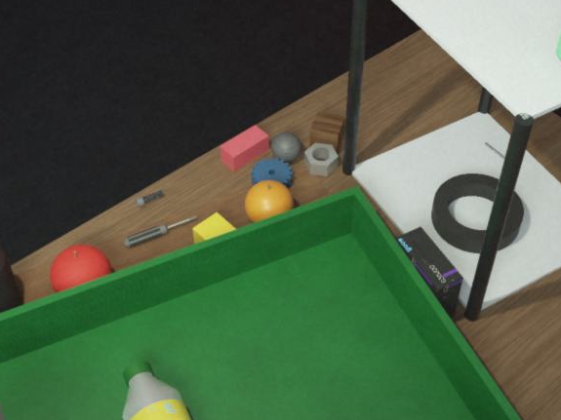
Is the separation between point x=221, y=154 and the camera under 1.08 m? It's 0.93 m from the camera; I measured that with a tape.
yes

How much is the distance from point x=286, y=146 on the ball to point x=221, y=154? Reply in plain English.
0.07 m

